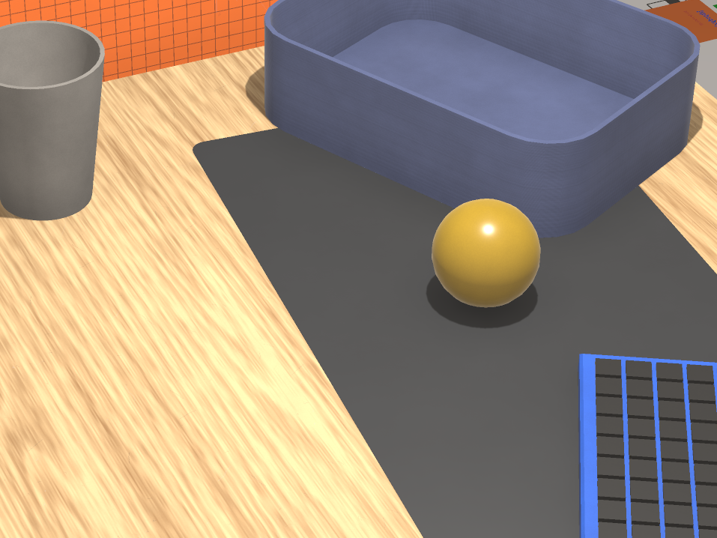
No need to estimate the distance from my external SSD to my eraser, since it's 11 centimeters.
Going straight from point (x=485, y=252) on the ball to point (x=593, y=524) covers 22 centimeters.
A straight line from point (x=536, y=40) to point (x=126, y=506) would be 59 centimeters long.
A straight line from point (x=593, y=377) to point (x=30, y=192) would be 41 centimeters long.
